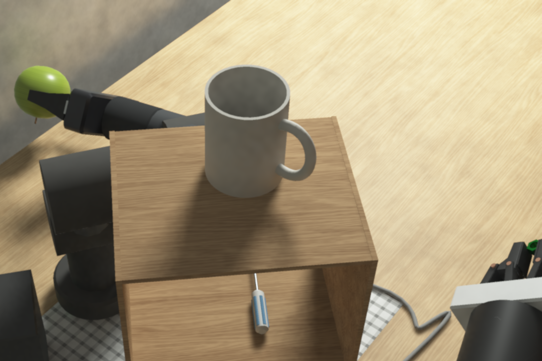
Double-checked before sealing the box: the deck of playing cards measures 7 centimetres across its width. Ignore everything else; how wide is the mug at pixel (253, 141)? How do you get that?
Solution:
Depth ≈ 79.1 cm
Opposite edges: (205, 131), (305, 130)
Apparent size = sqrt((305 - 205)^2 + (131 - 130)^2) = 100 px
Focal length ≈ 920 px
Physical size = depth * apparent size / focal length = 79.1 * 100 / 920 = 8.6 cm
